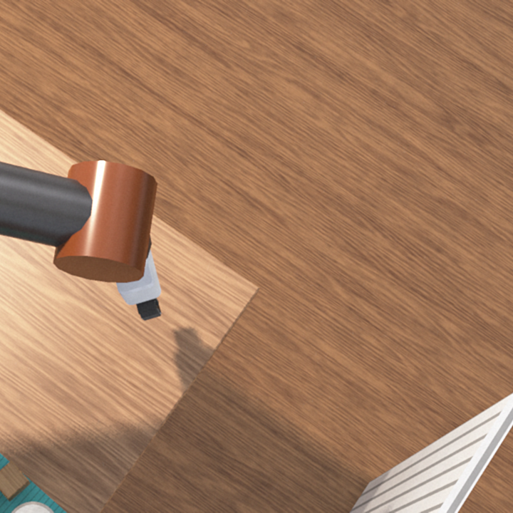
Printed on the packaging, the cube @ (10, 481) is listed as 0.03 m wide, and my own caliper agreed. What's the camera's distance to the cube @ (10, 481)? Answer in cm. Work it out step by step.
Physical size = 3.0 cm (your figure)
Opposite edges: (0, 490), (21, 471)
Size in the image = √((21 - 0)² + (490 - 471)²) = 28 px
Focal length ≈ 1390 px
Depth = focal length × physical size / size in the image = 1390 × 3.0 / 28 = 148.9 cm
